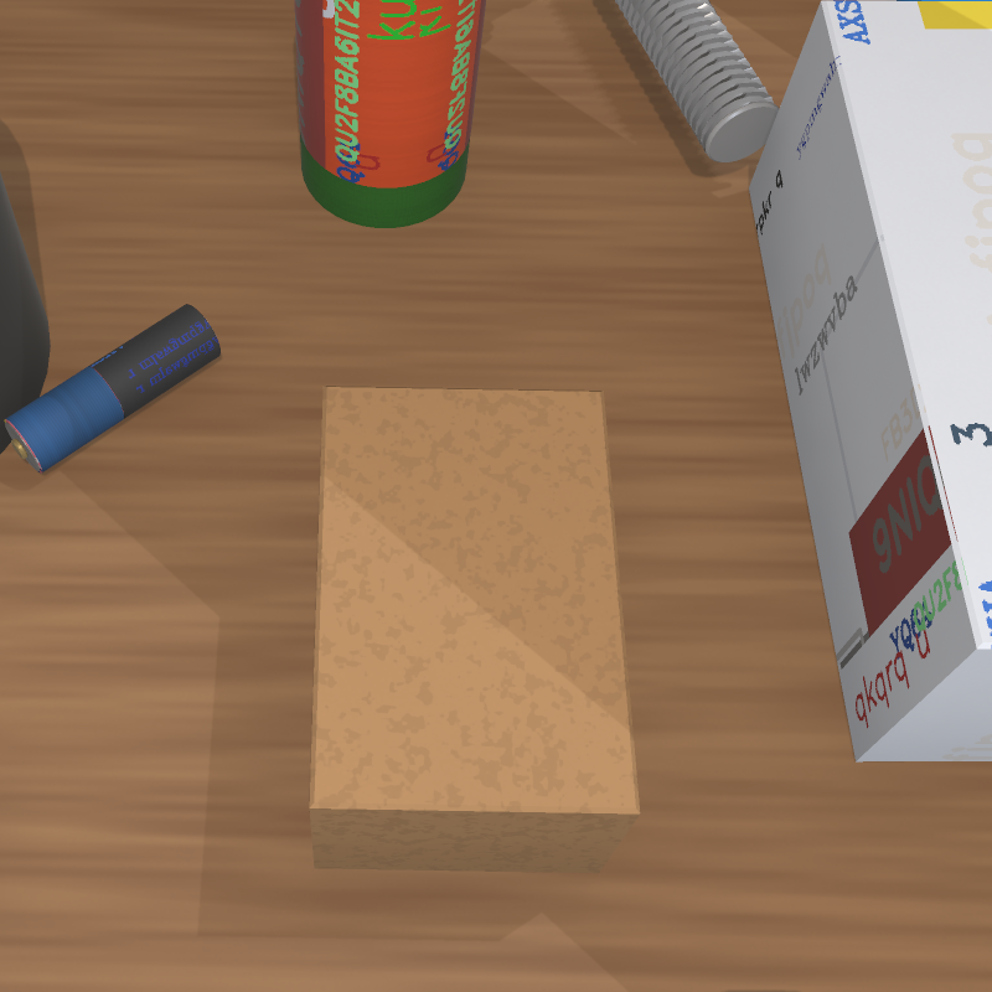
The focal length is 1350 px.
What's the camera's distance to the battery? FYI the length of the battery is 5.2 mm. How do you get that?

5.2 mm can't be right, so I'll go by the picture.
Actual span ~ 5.2 cm
Opposite edges: (16, 451), (208, 324)
Span in the image = sqrt((208 - 16)**2 + (451 - 324)**2) = 230 px
Depth = focal length * actual span / span in the image = 1350 * 5.2 / 230 = 30.5 cm
